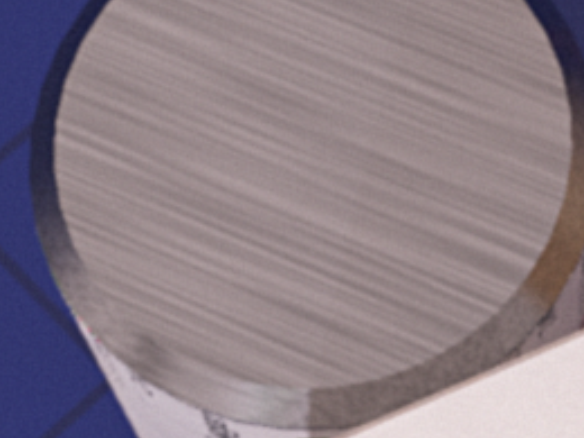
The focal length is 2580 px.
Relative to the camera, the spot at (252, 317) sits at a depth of 32.1 centimeters.
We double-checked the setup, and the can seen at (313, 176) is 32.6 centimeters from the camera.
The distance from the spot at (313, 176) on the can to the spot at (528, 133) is 2.8 centimeters.
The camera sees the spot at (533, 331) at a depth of 32.2 centimeters.
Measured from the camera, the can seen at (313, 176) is 32.6 centimeters away.
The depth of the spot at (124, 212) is 32.6 centimeters.
